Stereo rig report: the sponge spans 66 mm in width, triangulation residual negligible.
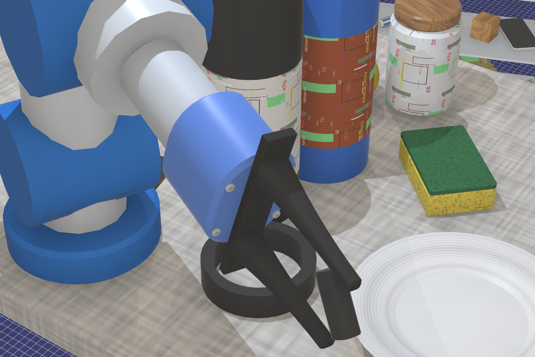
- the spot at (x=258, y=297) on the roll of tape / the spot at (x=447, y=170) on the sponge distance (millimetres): 210
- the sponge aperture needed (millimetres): 66
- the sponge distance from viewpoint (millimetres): 892
